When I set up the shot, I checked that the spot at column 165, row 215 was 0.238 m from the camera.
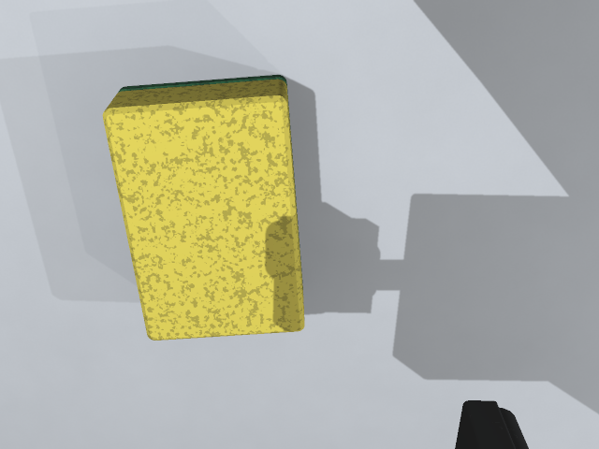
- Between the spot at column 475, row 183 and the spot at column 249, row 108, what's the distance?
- 0.093 m
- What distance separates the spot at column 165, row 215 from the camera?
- 0.238 m
